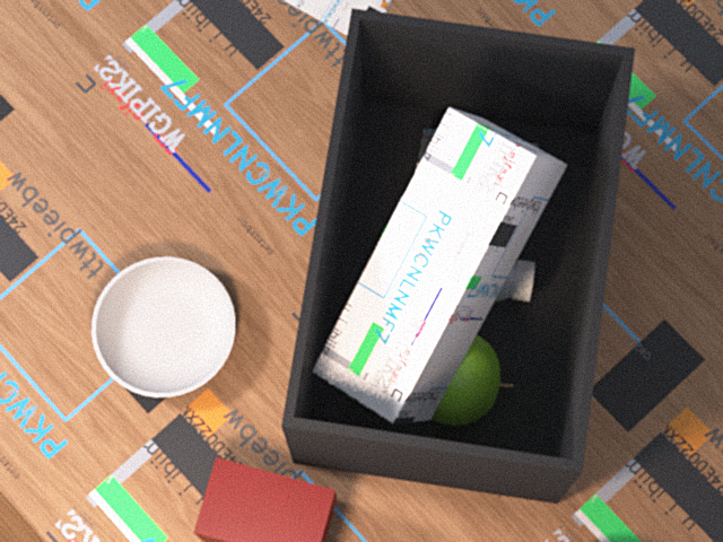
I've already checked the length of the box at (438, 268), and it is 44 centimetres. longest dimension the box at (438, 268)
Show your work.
Real span = 44.0 cm, as given
So the length is 44.0 cm.
